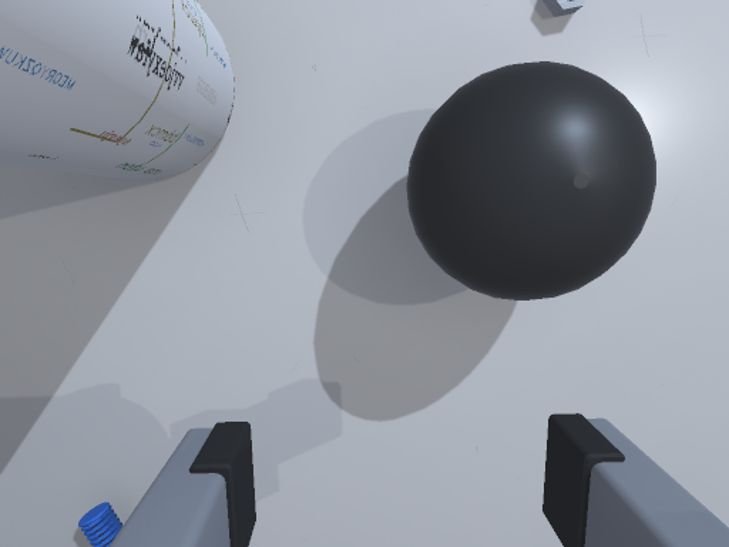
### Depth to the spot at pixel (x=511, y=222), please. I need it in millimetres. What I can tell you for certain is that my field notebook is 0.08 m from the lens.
109 millimeters

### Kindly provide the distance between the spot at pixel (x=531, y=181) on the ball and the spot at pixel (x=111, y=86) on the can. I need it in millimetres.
90 millimeters

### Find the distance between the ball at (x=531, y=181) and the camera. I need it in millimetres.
105 millimeters

